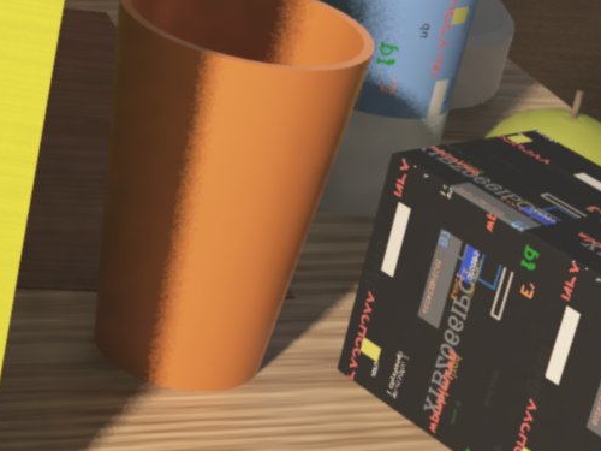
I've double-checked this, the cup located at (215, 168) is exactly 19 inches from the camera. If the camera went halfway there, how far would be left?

9.5 inches

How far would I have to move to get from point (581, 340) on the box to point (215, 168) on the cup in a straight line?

3.8 inches

